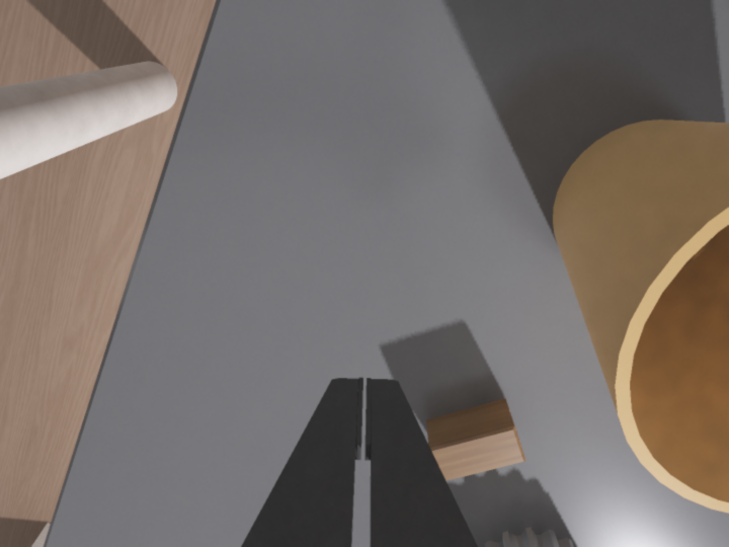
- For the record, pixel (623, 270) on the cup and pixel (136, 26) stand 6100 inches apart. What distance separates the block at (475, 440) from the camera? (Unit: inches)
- About 8.9 inches from the camera.
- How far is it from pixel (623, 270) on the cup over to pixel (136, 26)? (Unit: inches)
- Roughly 41.4 inches. The 6100 inches figure must have the wrong number or unit.
